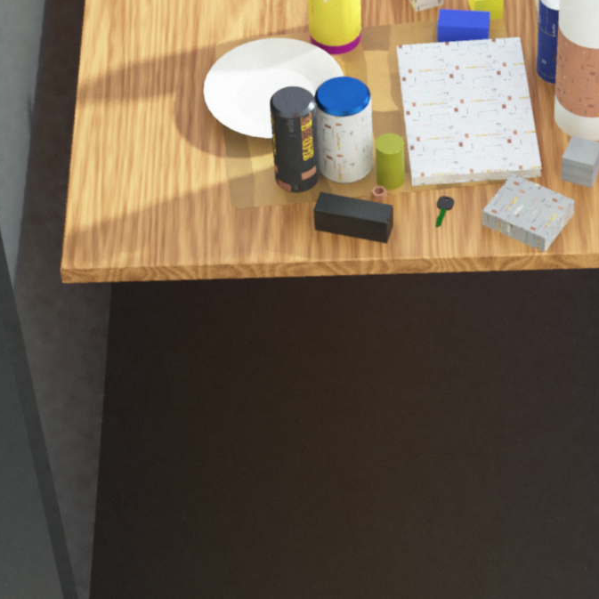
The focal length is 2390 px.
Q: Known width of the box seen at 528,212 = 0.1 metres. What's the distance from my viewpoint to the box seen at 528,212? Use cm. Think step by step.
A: True span ≈ 10.0 cm (as stated)
Opposite edges: (493, 197), (562, 227)
Span in the image = √((562 - 493)² + (227 - 197)²) = 75 px
Distance from the camera = focal length × true span / span in the image = 2390 × 10.0 / 75 = 318.7 cm
